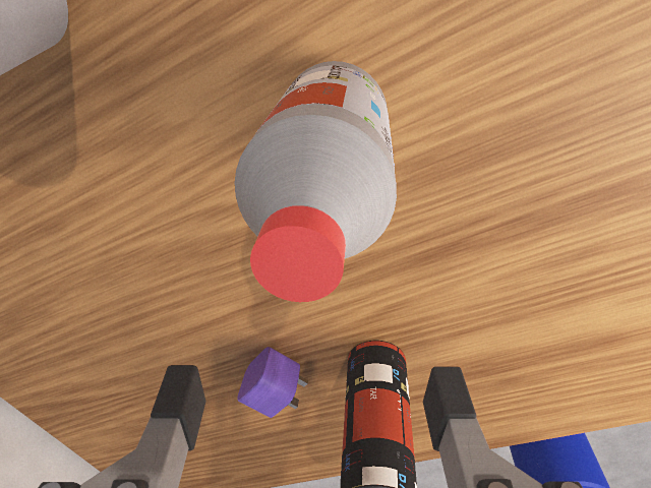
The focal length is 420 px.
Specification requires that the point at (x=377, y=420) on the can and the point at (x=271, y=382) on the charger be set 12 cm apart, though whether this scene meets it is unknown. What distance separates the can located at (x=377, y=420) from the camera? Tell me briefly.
Approximately 30.3 cm.
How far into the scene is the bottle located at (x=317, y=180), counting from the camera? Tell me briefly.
About 14.4 cm.
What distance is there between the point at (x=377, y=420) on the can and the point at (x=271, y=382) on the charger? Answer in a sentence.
It's about 10.2 cm.
